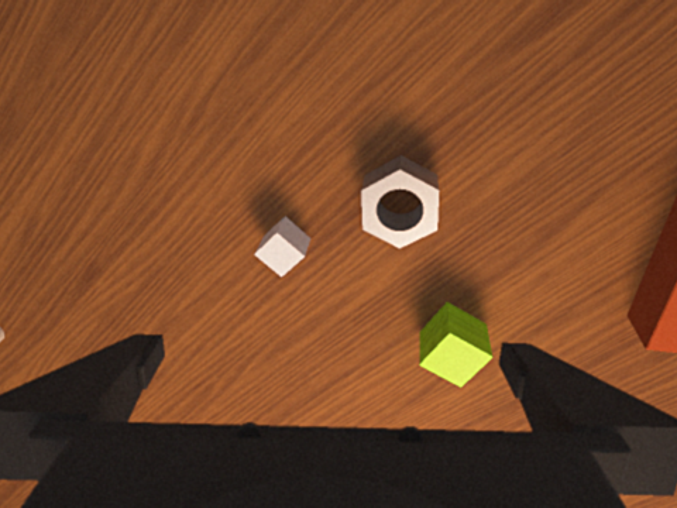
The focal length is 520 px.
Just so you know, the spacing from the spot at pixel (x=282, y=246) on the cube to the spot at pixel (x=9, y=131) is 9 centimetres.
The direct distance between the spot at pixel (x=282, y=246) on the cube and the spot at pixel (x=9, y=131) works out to 9 centimetres.
